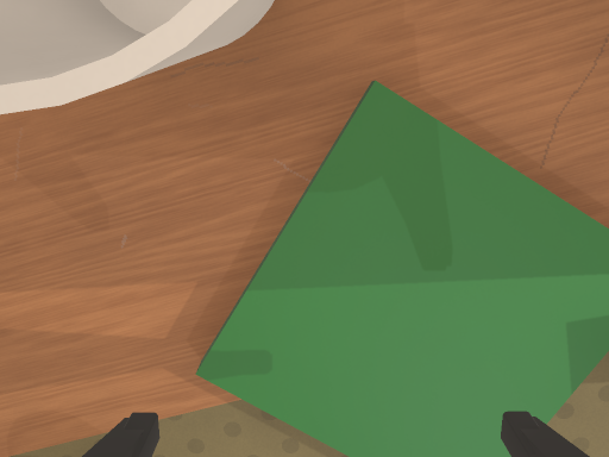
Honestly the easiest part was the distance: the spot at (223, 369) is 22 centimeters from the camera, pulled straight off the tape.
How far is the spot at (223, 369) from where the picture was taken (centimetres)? That's given as 22 centimeters.
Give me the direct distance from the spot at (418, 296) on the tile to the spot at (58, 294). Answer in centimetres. It comes to 15.6 centimeters.
